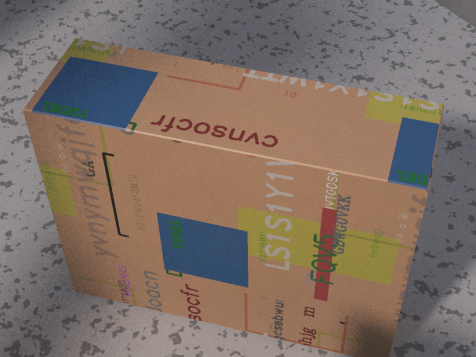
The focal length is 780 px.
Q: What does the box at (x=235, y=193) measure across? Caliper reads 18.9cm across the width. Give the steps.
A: Real size ~ 18.9 cm (from the question)
So the width is 18.9 cm.
